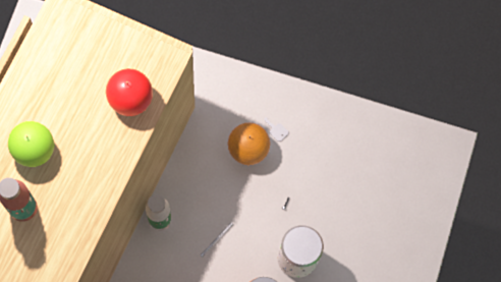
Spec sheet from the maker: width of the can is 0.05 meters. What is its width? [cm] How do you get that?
Real span = 5.0 cm, as given
Answer: 5.0 cm
